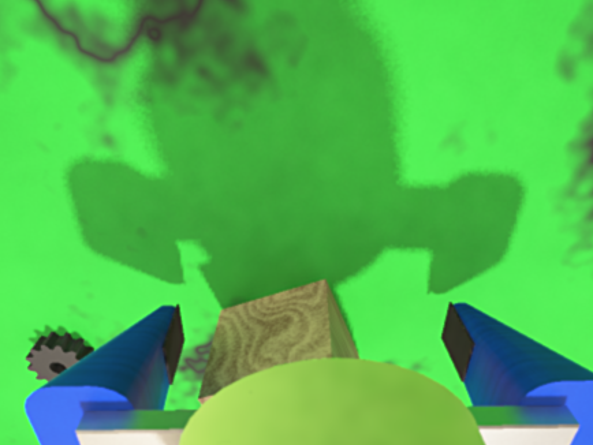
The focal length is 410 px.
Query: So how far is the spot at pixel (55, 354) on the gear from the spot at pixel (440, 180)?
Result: roughly 0.159 m
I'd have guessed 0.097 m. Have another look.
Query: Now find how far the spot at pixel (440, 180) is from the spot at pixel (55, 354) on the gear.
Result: roughly 0.159 m
